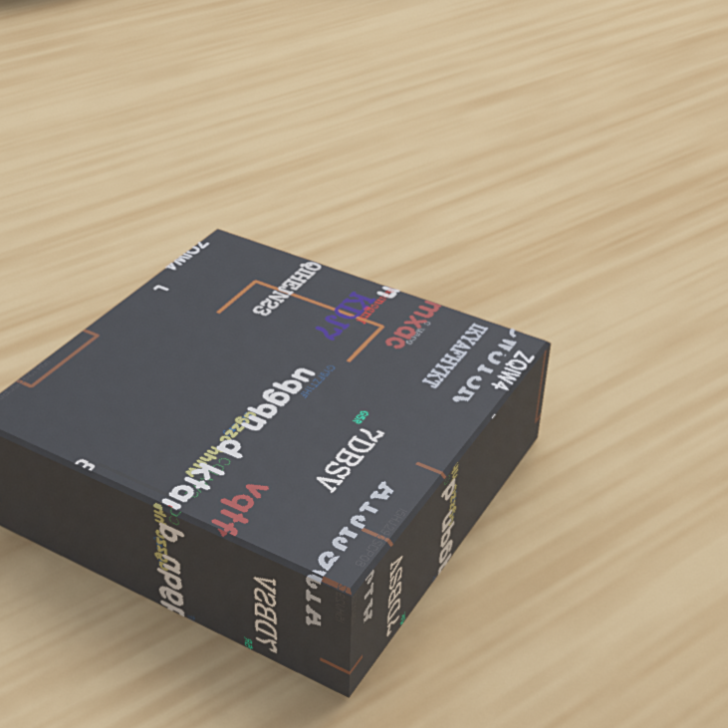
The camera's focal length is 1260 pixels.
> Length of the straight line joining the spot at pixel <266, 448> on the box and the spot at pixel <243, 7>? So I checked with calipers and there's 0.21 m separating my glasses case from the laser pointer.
0.277 m.
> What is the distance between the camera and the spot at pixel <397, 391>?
0.24 m.
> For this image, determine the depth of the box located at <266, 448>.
0.226 m.
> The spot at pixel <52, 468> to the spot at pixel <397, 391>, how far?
0.065 m.
